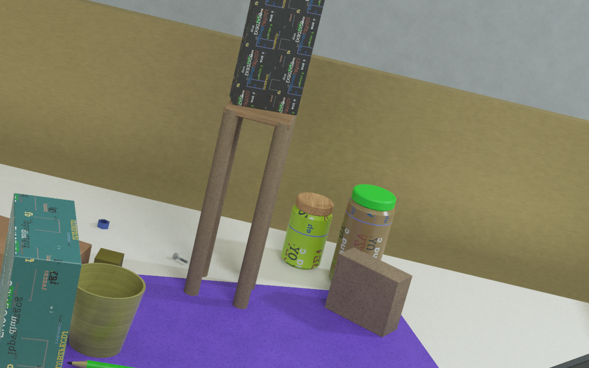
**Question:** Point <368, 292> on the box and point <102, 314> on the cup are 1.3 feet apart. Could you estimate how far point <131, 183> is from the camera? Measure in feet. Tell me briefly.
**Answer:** Measured from the camera, point <131, 183> is 6.5 feet away.

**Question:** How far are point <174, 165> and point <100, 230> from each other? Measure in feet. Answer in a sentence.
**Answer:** A string stretched from point <174, 165> to point <100, 230> would measure 0.8 feet.

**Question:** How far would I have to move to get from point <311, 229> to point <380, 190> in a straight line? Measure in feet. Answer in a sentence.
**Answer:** The segment joining point <311, 229> and point <380, 190> has a length of 0.4 feet.

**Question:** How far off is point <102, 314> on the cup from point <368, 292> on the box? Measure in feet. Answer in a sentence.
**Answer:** As the crow flies, point <368, 292> on the box to point <102, 314> on the cup is 1.3 feet.

